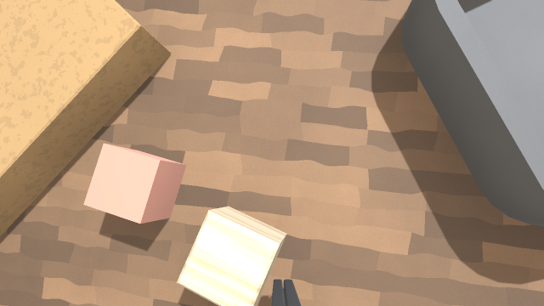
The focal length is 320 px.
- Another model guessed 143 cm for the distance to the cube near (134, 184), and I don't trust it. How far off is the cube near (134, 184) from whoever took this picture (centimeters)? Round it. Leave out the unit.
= 14
